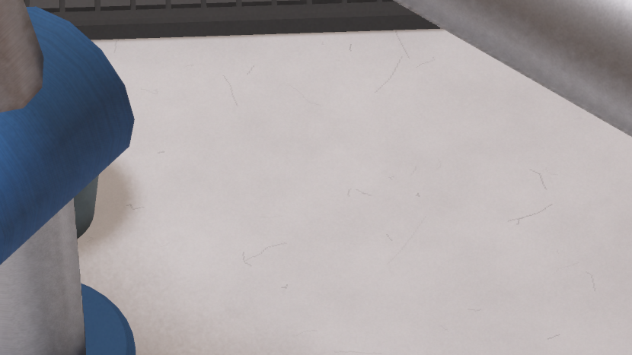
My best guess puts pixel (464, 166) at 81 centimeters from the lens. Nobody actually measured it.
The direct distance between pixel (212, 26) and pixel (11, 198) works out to 36.2 centimeters.
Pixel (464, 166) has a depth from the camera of 135.1 centimeters.
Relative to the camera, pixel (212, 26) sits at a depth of 141.9 centimeters.
